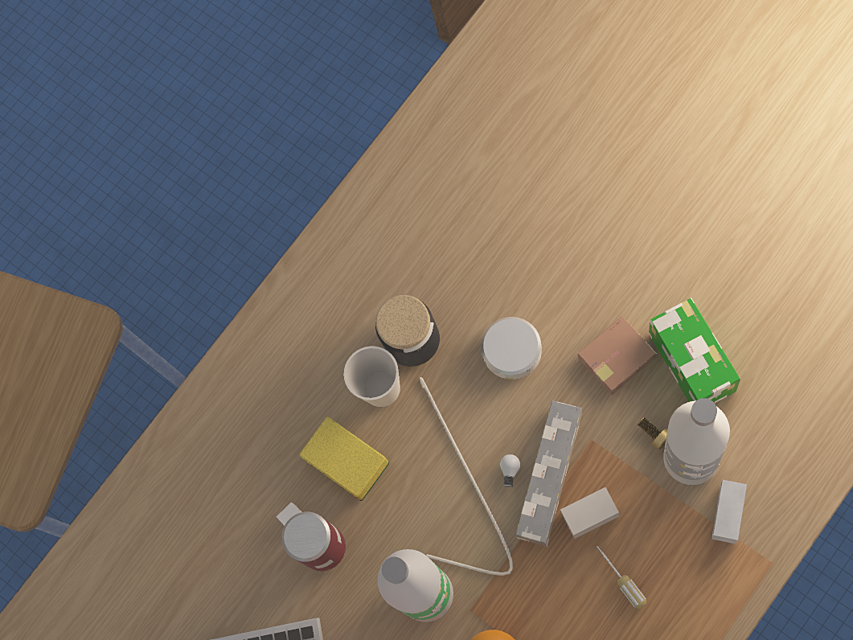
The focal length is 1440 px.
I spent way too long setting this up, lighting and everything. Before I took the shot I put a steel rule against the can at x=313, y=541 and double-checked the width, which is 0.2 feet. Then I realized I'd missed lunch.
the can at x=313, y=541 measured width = 0.2 feet
